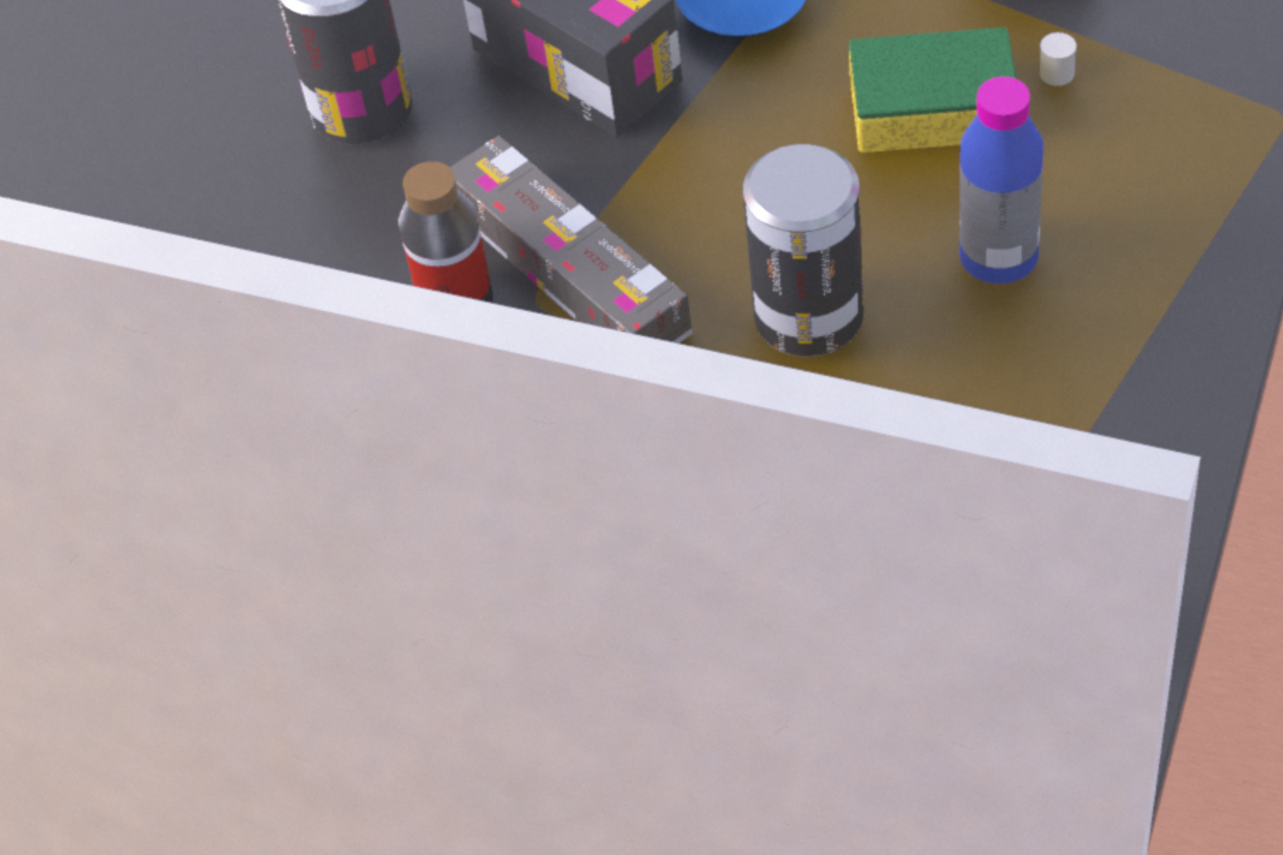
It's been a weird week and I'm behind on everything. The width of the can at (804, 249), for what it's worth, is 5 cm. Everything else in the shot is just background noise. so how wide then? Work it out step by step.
True span ≈ 5.0 cm, as given
There's nothing to calculate: the width is 5.0 cm.
